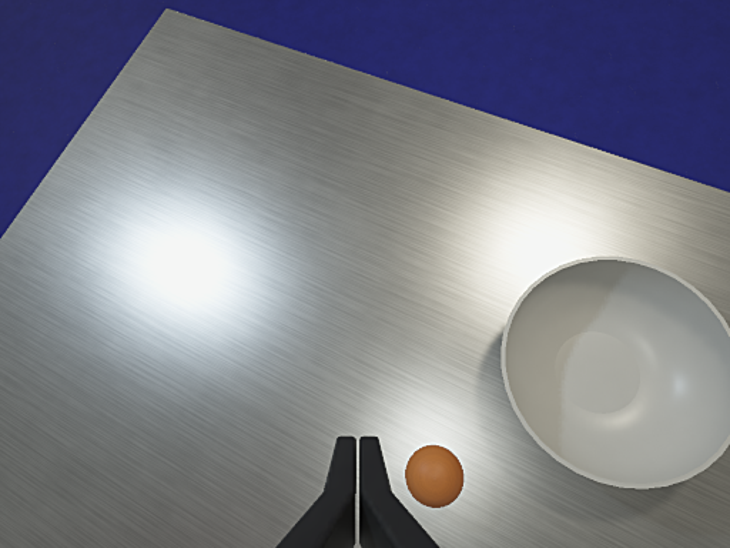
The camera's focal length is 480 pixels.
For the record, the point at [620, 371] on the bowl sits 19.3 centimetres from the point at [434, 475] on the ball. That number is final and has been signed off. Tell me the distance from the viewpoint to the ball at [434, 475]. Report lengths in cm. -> That's 38.1cm.
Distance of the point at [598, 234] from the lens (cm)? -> 47.4cm from the camera.
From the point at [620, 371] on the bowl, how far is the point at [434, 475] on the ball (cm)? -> No need to estimate: it's 19.3cm.
